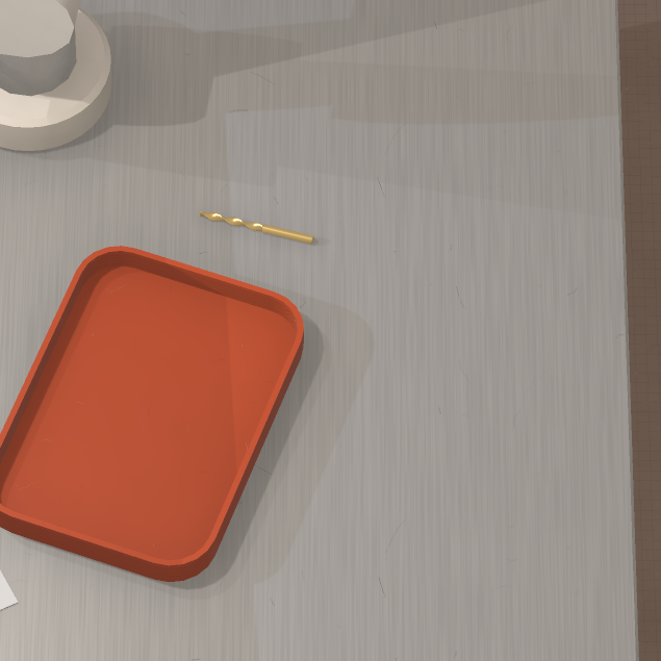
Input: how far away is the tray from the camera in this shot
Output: I'd estimate 3.49 m.
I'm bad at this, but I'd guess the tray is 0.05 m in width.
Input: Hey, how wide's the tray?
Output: Maybe 0.16 m.
